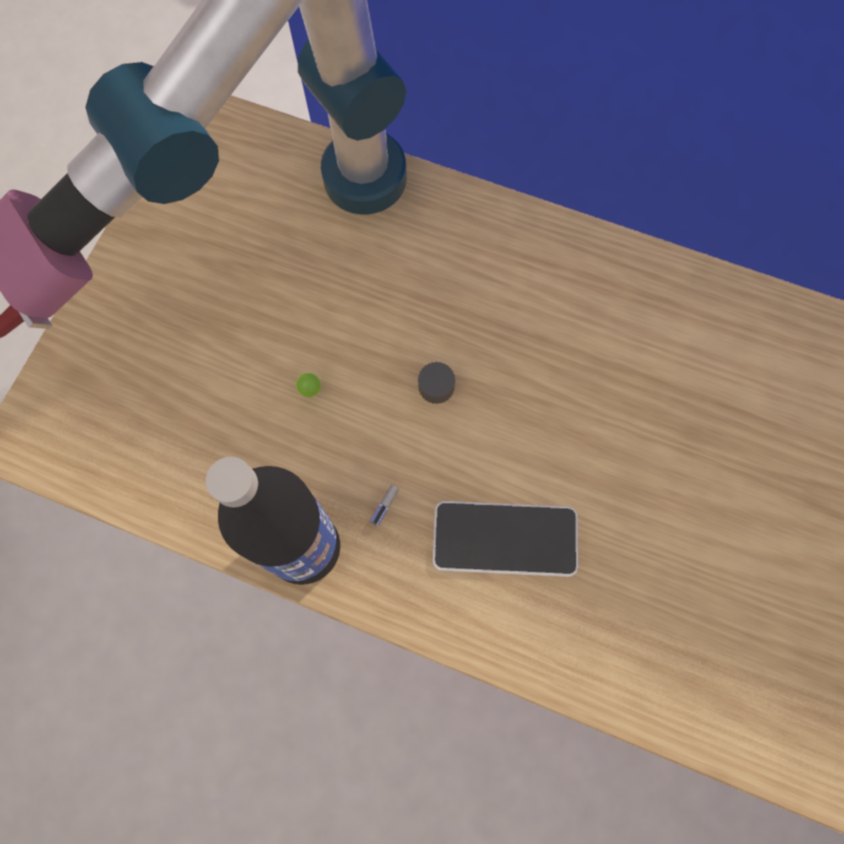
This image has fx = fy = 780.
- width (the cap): 3.8 cm
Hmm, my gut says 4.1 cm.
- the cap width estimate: 3.8 cm
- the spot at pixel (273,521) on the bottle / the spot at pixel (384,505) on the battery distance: 23.2 cm
